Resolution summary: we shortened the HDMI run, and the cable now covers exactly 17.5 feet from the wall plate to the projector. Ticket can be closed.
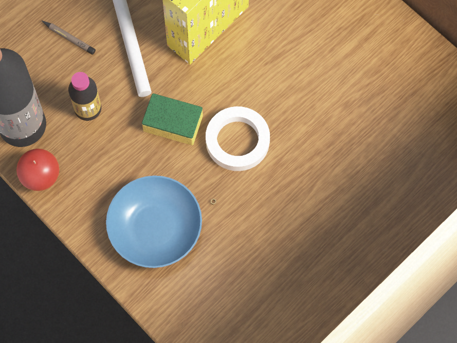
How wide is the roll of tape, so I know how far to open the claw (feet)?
0.4 feet.
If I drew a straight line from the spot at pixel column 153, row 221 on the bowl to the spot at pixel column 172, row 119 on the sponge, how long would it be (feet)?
0.6 feet.
